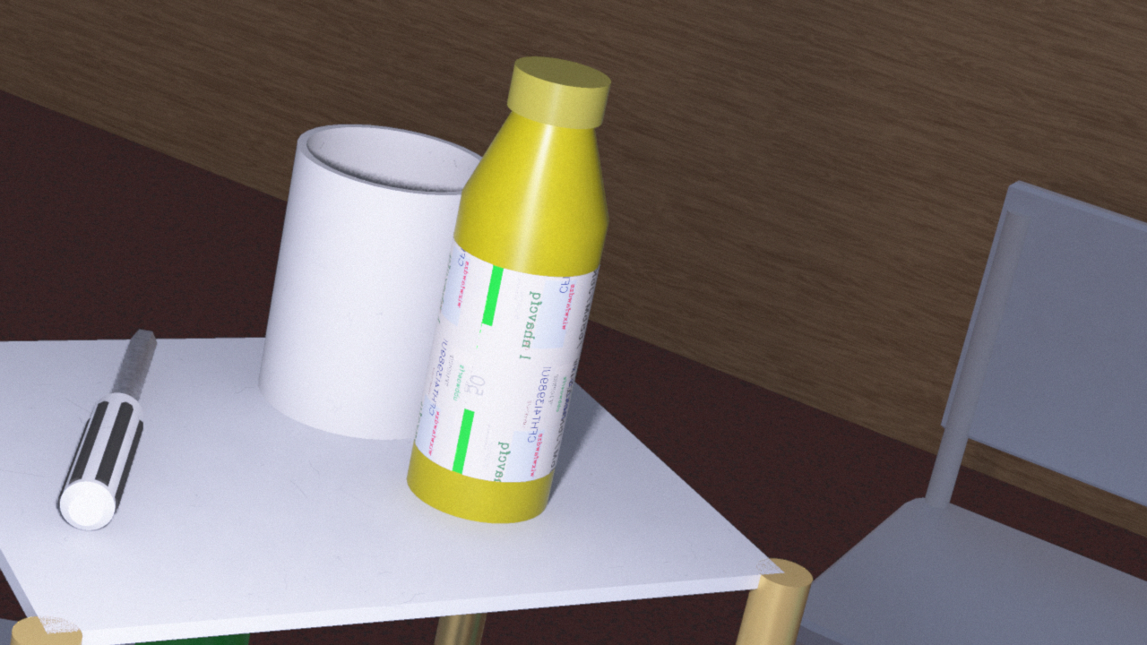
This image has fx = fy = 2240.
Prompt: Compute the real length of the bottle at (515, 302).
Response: 14.8cm

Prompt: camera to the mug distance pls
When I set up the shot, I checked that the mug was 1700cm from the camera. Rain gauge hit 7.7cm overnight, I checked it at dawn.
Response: It looks closer to 73.4cm, so I'd double-check that 1700cm.

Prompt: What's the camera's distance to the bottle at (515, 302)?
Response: 68.7cm

